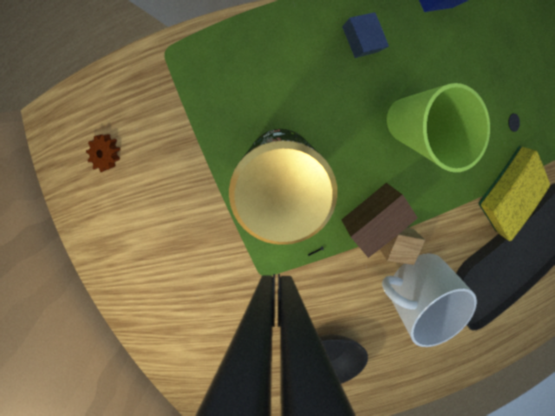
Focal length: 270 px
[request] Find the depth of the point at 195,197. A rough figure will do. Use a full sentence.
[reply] Relative to the camera, the point at 195,197 sits at a depth of 0.29m.
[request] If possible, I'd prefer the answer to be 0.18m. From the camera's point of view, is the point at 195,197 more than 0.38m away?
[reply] no
